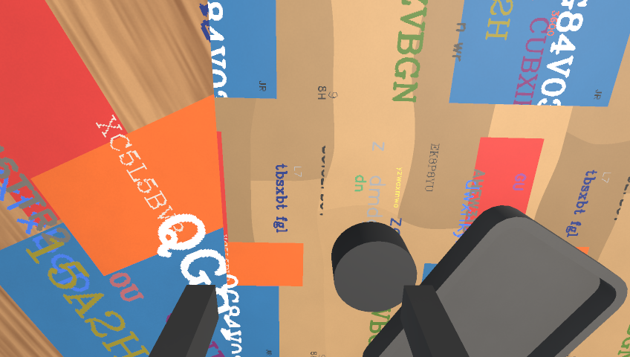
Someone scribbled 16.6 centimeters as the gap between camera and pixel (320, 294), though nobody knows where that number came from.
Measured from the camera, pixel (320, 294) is 19.3 centimeters away.
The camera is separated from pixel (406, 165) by 16.9 centimeters.
